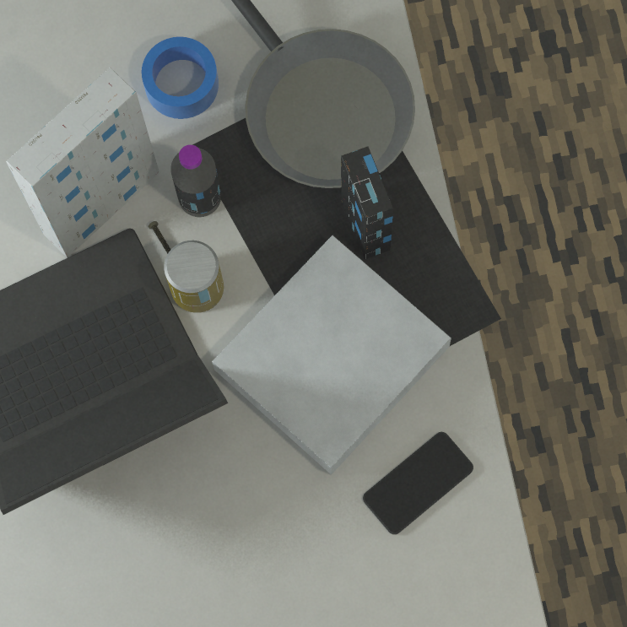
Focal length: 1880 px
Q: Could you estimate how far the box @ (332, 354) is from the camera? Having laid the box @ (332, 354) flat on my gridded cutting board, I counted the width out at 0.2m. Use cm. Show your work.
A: True size = 20.0 cm (given)
Edge pixels: (270, 420), (392, 287)
Apparent size = sqrt((392 - 270)^2 + (420 - 287)^2) = 180 px
Depth = focal length * true size / apparent size = 1880 * 20.0 / 180 = 208.9 cm
